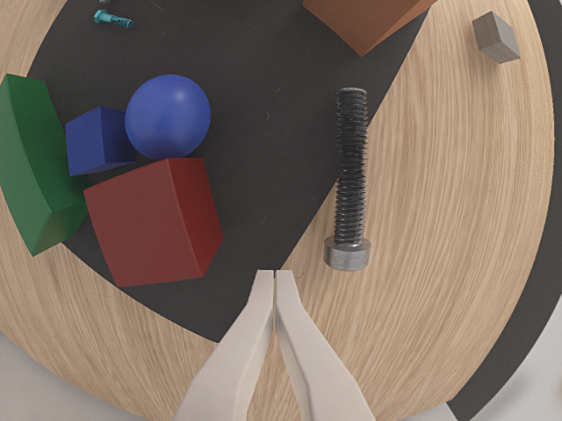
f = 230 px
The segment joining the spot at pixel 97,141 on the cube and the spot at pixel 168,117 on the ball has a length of 4.5 centimetres.
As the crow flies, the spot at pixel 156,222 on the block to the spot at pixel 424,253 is 15.9 centimetres.
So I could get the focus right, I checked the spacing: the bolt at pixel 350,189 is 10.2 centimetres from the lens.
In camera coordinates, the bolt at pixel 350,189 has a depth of 10.2 centimetres.
